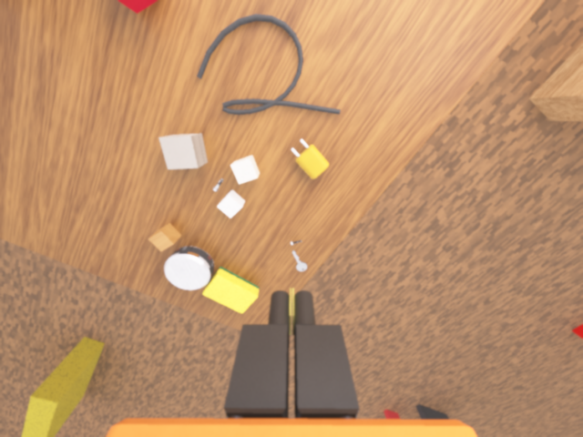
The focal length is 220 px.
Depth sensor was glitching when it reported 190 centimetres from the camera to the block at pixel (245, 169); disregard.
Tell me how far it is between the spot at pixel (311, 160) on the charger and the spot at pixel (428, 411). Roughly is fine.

282 centimetres

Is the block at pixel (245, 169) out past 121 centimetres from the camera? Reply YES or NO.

NO

